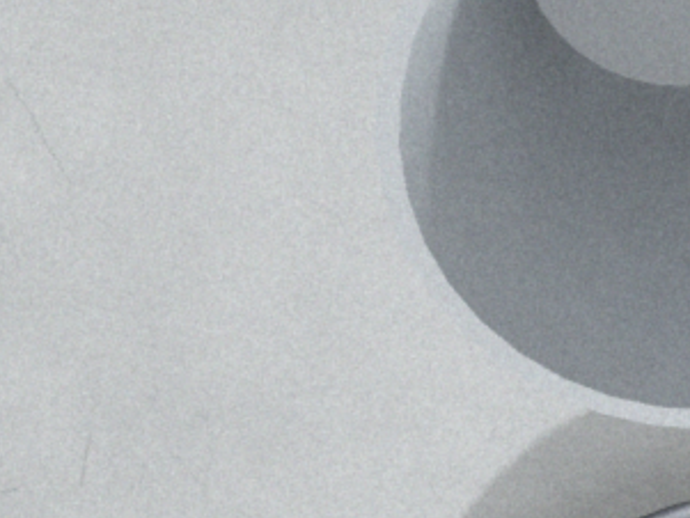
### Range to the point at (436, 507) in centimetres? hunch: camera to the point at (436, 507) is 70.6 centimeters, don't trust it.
Around 35.4 centimeters

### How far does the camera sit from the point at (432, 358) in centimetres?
Around 33.7 centimeters

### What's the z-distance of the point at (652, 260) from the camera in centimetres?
Around 26.3 centimeters

